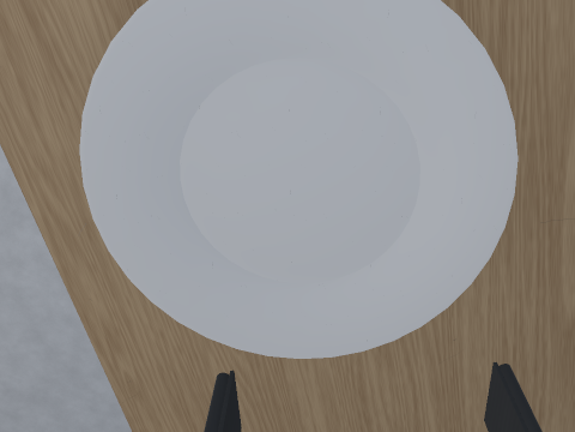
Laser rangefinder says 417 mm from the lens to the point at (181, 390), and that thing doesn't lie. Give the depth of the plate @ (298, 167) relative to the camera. ~323 mm
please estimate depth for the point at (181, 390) 417 mm
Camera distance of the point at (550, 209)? ~327 mm
